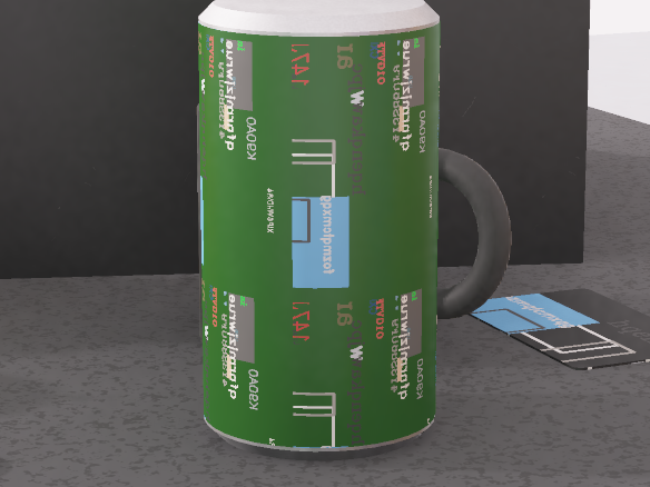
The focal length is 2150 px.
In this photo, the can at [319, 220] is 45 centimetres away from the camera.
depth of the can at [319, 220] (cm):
45
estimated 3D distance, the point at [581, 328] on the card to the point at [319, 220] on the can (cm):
14
